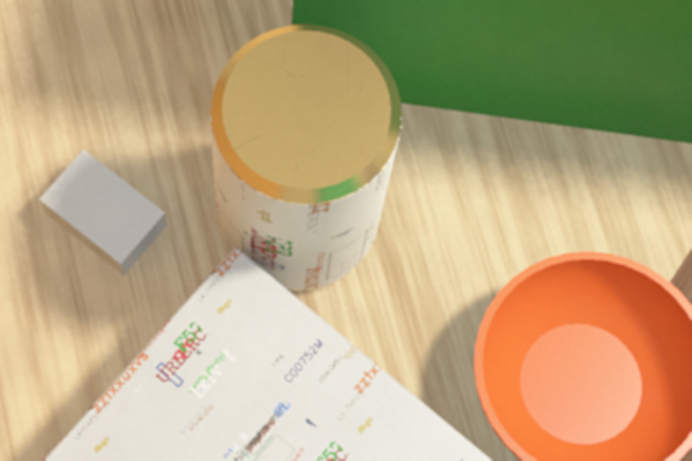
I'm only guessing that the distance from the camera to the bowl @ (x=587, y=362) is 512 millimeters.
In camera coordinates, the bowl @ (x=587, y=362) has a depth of 691 millimeters.
